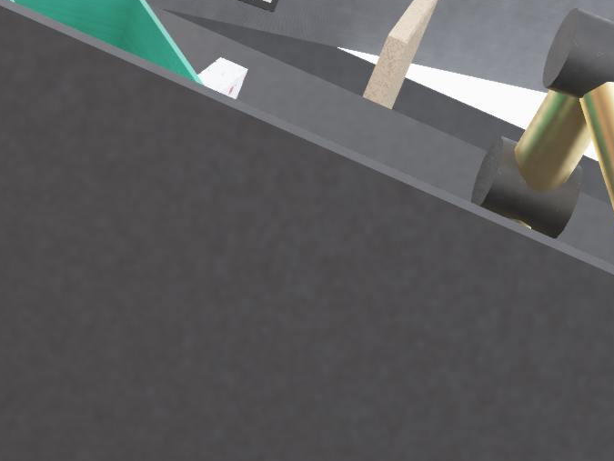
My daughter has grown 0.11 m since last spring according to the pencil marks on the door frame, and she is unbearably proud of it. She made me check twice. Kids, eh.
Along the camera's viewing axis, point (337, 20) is 6.37 m out.
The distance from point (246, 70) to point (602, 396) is 1.13 m.
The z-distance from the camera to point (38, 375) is 1.36 m.
